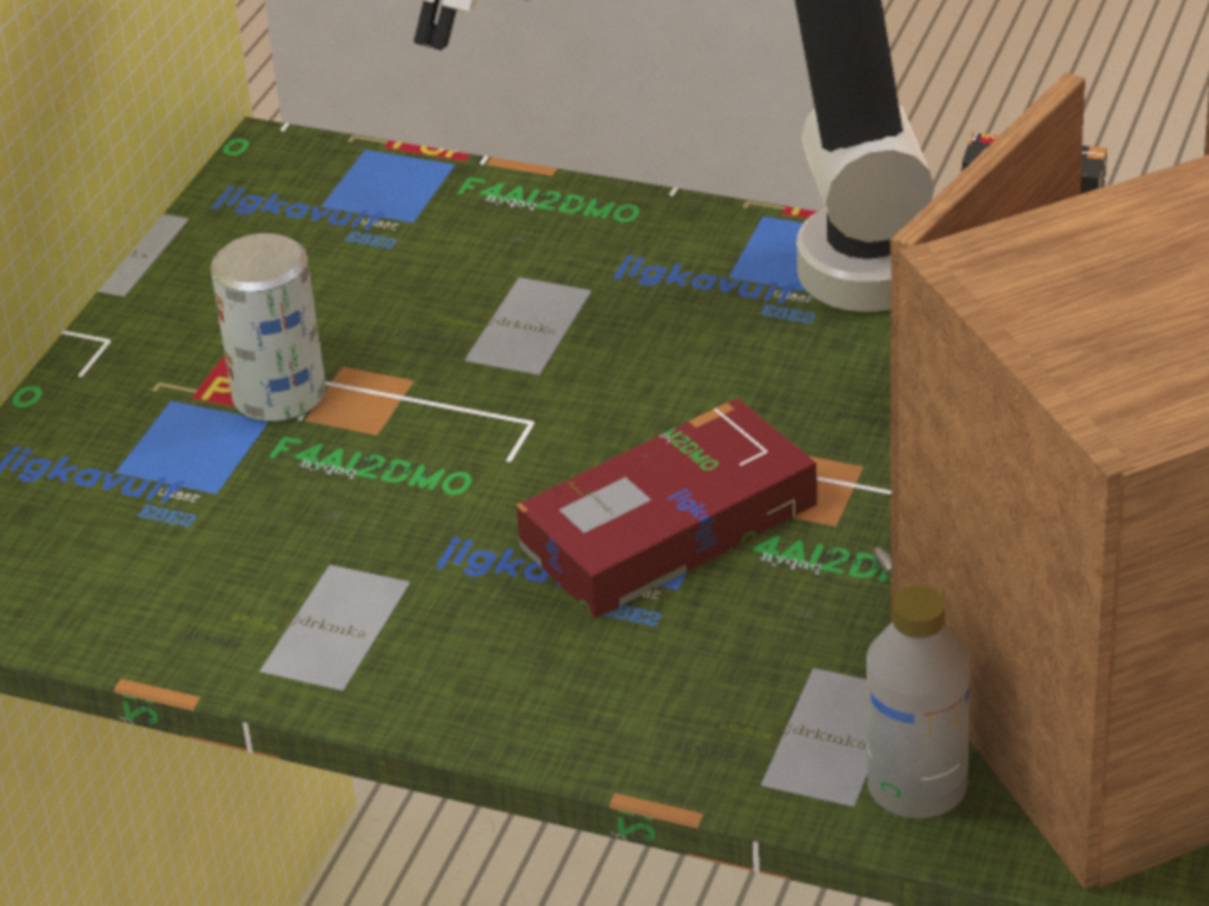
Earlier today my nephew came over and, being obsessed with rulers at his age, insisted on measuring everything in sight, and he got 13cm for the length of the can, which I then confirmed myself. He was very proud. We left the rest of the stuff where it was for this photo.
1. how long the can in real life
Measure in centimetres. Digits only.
13
